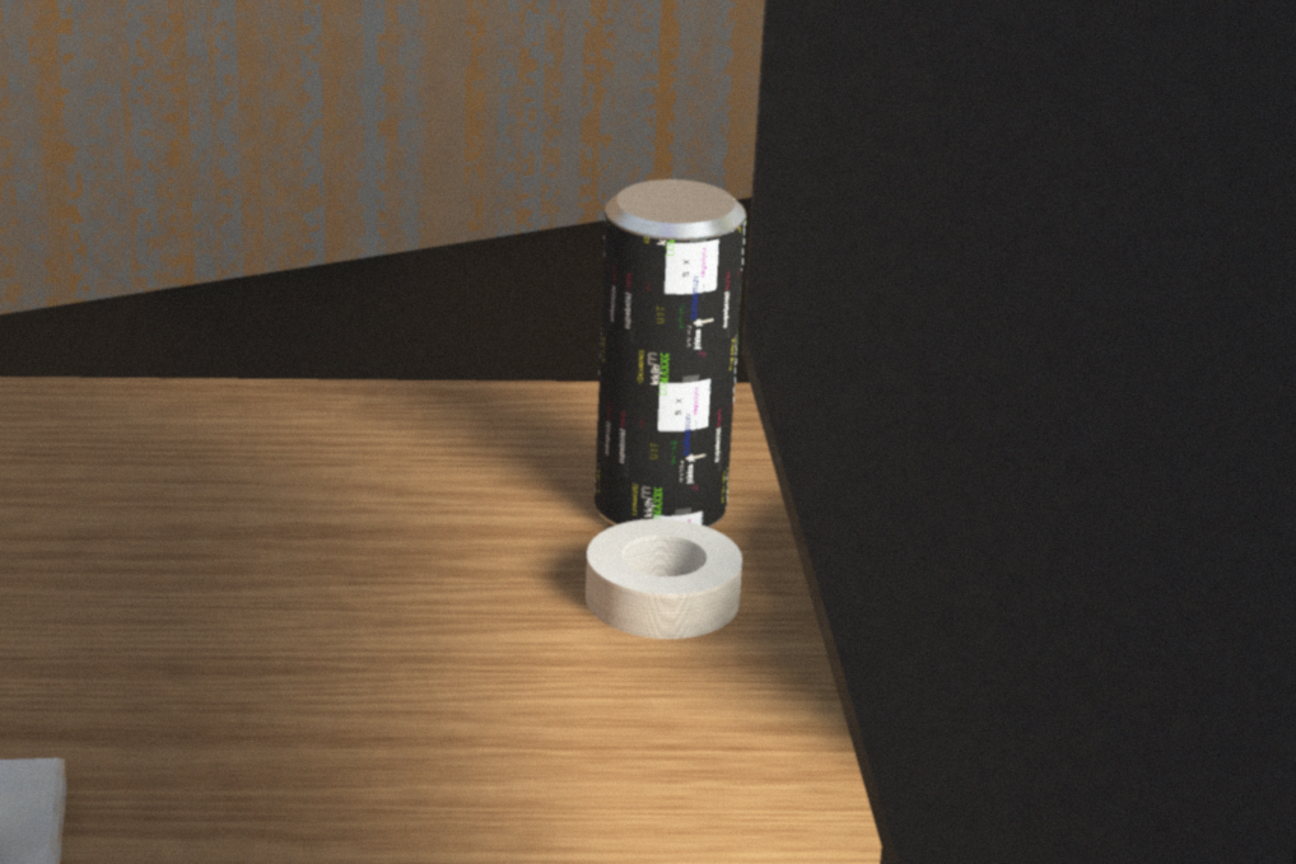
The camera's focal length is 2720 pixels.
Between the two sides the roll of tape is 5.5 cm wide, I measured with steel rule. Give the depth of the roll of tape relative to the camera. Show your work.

Real size ~ 5.5 cm (as stated)
Endpoints: (586, 578), (740, 578)
Size in the image = 740 - 586 = 154 px
Distance from the camera = focal length * real size / size in the image = 2720 * 5.5 / 154 = 97.1 cm
